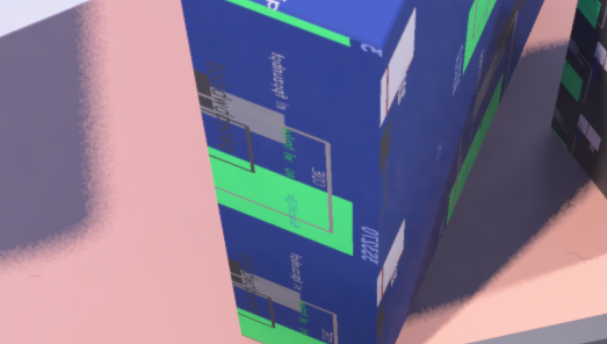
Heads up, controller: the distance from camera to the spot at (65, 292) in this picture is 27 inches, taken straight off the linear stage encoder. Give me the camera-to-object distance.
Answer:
27 inches.
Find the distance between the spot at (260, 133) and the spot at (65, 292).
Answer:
8 inches.
